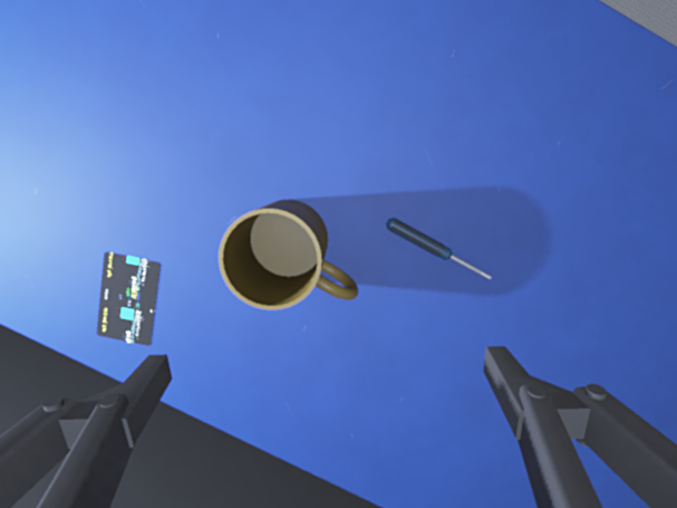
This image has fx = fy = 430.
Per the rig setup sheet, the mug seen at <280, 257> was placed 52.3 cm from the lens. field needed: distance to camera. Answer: 52.3 cm
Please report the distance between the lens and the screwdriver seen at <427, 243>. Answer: ~50.4 cm
